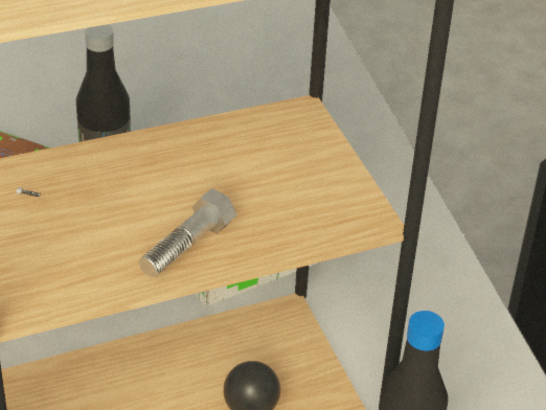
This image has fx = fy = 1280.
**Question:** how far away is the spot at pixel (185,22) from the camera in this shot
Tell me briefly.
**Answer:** The spot at pixel (185,22) sits 1806 mm from the camera.

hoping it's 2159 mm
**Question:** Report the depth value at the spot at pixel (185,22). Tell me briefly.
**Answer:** The camera is separated from the spot at pixel (185,22) by 1806 mm.

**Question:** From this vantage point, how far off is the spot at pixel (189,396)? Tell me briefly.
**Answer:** The distance between the lens and the spot at pixel (189,396) is 1299 mm.

